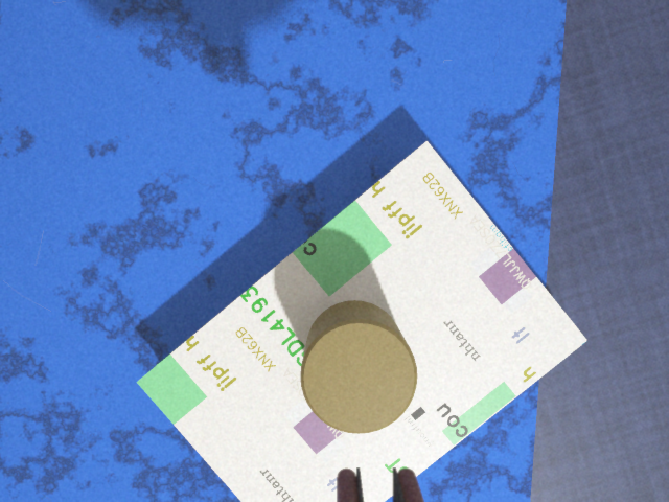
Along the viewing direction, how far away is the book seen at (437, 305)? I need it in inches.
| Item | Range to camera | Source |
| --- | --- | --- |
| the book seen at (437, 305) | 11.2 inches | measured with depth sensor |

It's 11.2 inches away.

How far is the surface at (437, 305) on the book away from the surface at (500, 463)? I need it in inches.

I get 4.9 inches.

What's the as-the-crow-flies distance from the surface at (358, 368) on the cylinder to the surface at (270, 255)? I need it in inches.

Straight line: 4.4 inches.

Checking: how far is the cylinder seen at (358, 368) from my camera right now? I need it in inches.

That's 9.1 inches.

